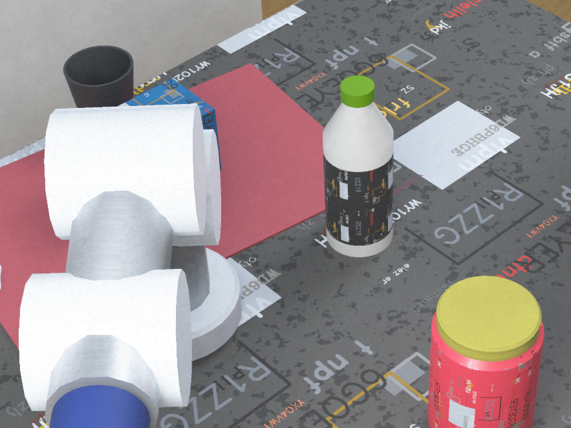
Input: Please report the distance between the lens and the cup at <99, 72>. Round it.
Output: 137 cm
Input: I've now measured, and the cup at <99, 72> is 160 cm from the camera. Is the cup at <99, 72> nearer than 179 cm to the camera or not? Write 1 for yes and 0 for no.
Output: 1
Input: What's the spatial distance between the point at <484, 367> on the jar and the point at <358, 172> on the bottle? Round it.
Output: 30 cm
